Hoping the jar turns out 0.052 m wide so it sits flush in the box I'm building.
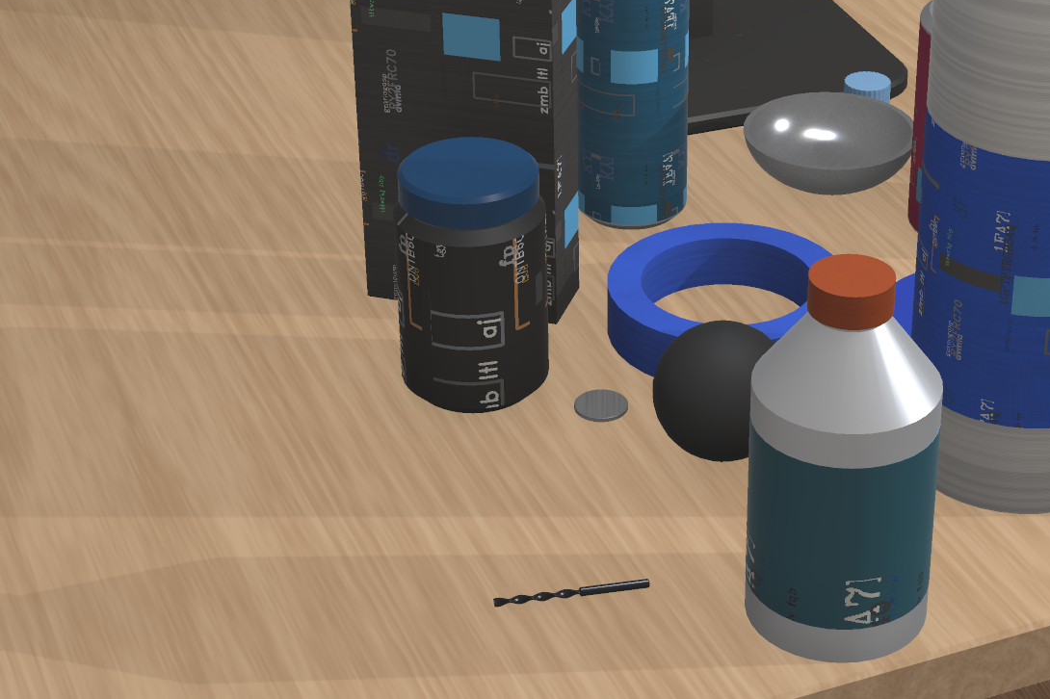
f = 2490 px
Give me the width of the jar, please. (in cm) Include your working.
Depth: about 101.9 cm
Edge pixels: (397, 276), (546, 272)
Apparent size = sqrt((546 - 397)^2 + (276 - 272)^2) = 149 px
Actual size = depth * apparent size / focal length = 101.9 * 149 / 2490 = 6.1 cm
